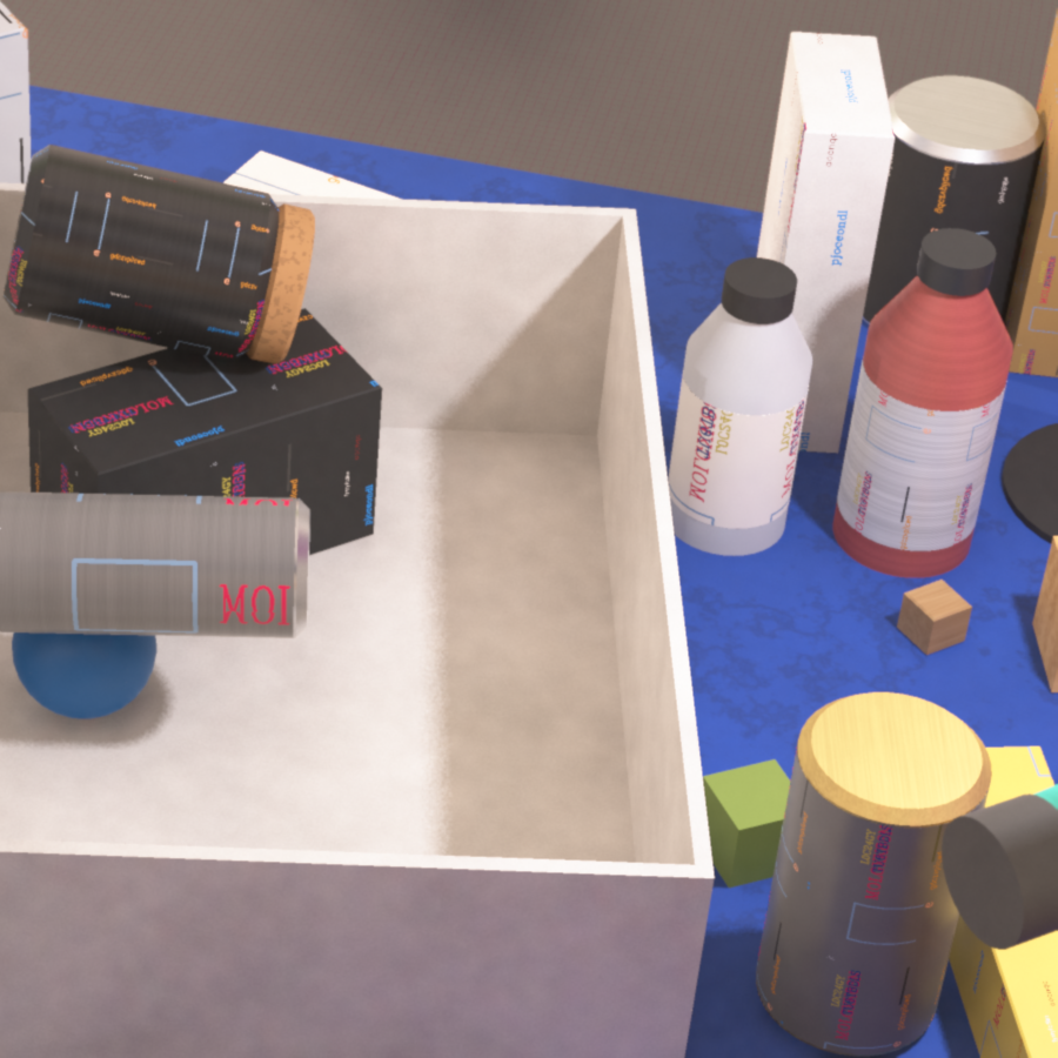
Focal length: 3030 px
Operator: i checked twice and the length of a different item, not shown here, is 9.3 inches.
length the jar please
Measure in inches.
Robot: 4.6 inches
